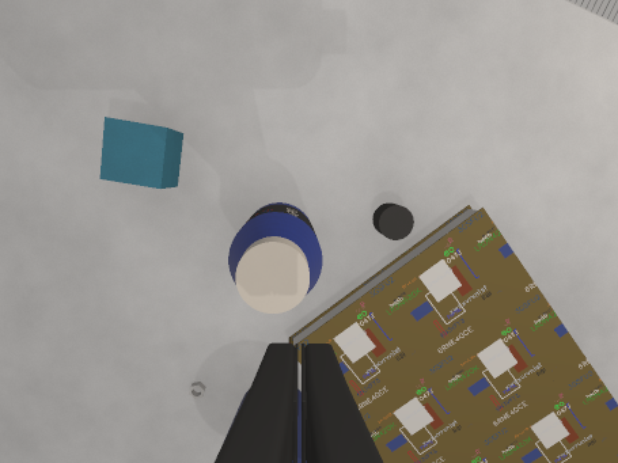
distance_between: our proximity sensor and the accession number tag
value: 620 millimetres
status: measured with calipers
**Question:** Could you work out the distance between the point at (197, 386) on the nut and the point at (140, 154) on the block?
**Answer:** It comes to 158 millimetres.

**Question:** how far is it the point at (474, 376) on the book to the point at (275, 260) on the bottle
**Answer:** It's about 179 millimetres.

